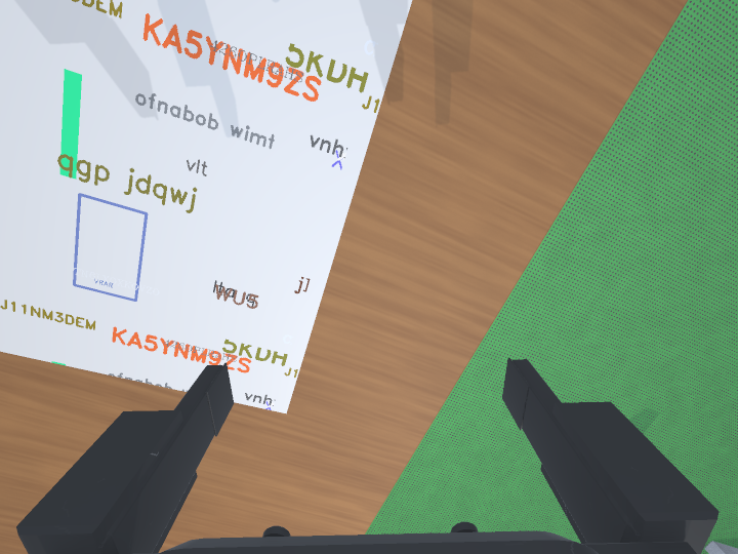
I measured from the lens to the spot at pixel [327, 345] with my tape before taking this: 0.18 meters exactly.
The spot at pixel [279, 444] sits 0.2 meters from the camera.
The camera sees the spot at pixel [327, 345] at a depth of 0.18 meters.
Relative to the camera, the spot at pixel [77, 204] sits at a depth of 0.15 meters.
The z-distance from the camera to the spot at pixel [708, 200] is 0.697 meters.
